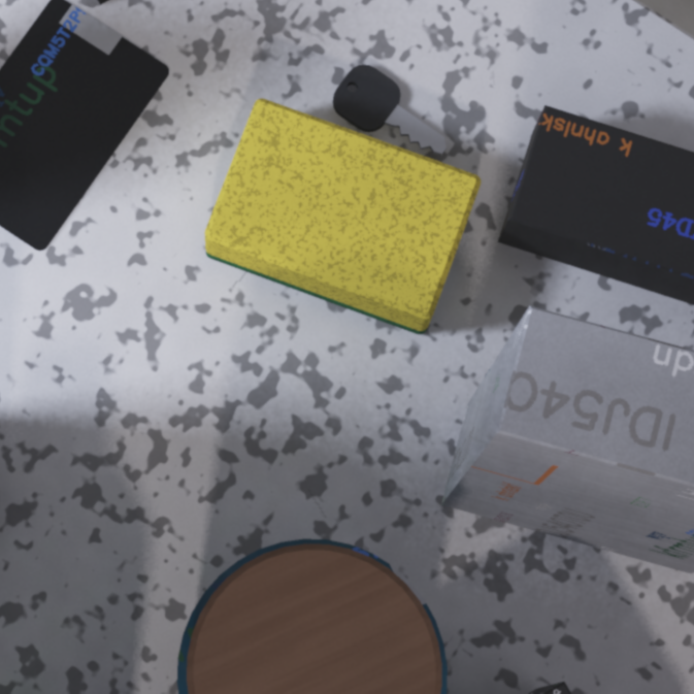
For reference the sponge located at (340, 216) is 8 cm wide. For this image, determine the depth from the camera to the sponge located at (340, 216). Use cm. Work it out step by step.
True span = 8.0 cm, as given
Edge pixels: (227, 174), (453, 256)
Apparent span = √((453 - 227)² + (256 - 174)²) = 240 px
Focal length ≈ 2210 px
Depth = focal length · true span / apparent span = 2210 · 8.0 / 240 = 73.7 cm
